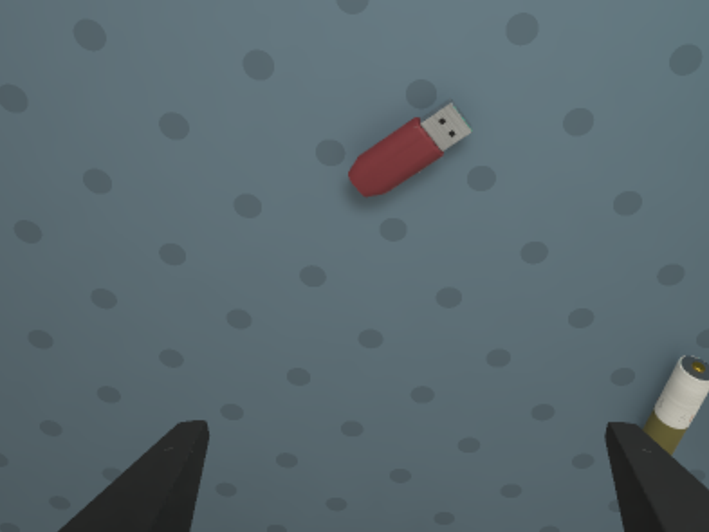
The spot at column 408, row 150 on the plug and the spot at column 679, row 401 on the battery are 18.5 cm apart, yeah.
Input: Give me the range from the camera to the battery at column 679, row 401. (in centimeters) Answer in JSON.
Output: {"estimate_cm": 32.5}
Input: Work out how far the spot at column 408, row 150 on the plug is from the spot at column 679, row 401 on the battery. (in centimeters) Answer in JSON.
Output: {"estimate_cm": 18.5}
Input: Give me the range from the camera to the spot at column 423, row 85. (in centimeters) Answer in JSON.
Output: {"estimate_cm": 26.1}
